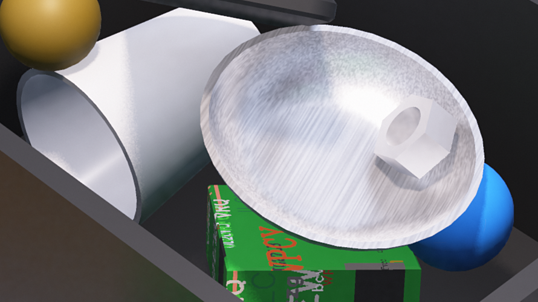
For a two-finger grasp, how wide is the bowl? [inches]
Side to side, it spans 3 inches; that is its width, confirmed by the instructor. 3
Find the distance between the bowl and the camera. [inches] 24.3
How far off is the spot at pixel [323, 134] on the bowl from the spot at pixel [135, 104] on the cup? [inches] 2.5
